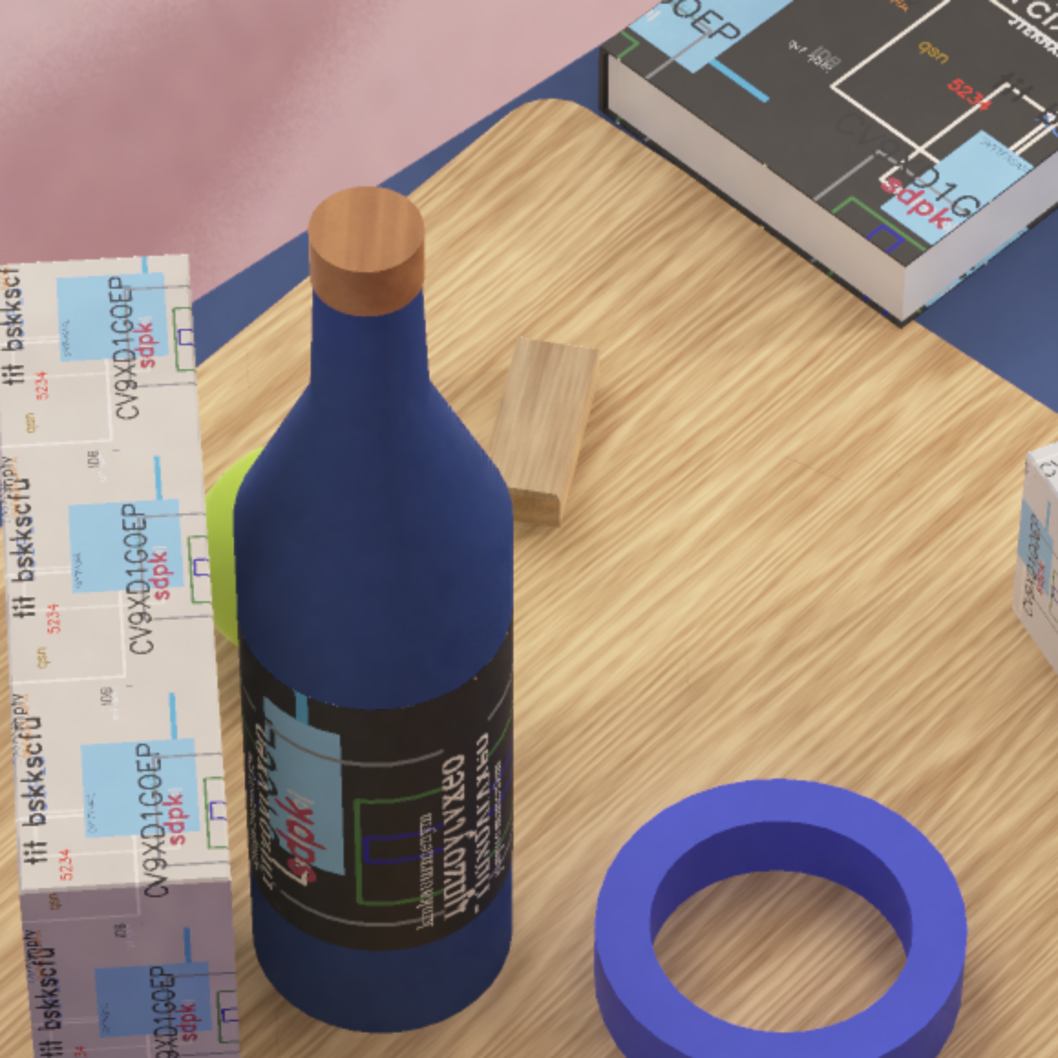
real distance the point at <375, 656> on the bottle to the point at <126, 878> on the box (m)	0.2
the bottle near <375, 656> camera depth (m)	1.85
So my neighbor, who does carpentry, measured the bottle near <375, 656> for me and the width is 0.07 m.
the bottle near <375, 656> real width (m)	0.07
